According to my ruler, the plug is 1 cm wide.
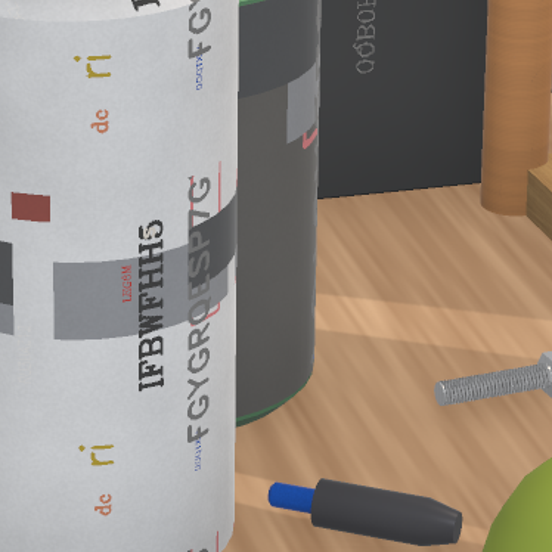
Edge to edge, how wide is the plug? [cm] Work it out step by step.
Physical size = 1.0 cm (your figure)
No estimate is needed, so the answer is 1.0 cm.
